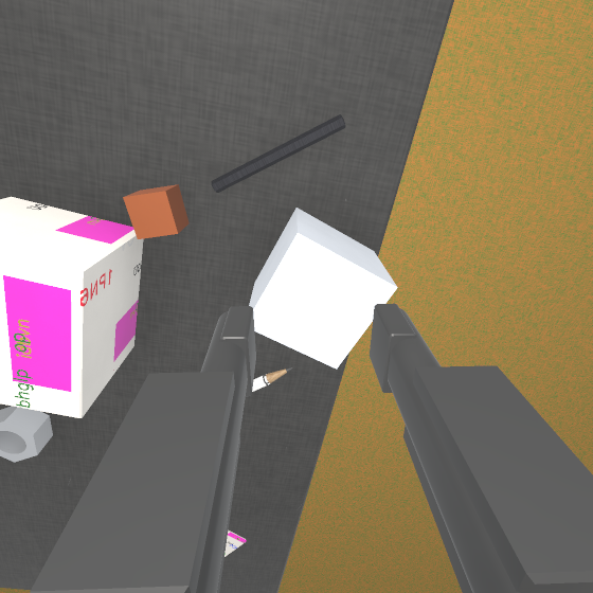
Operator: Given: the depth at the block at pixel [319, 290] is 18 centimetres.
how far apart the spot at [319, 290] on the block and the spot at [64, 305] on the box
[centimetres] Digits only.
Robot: 12.2
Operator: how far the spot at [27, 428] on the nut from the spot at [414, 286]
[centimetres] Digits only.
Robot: 109.3
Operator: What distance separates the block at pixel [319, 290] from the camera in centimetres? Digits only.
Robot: 18
